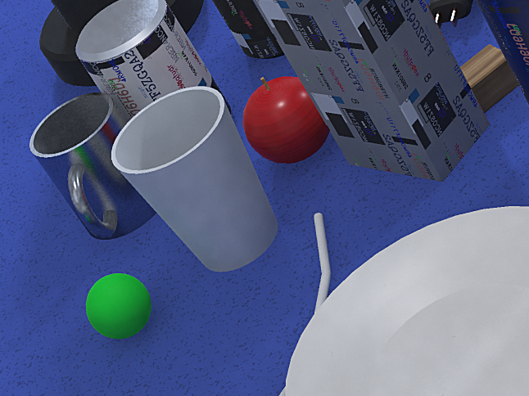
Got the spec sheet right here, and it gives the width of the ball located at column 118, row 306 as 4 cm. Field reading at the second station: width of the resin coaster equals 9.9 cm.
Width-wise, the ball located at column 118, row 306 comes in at 4 cm.
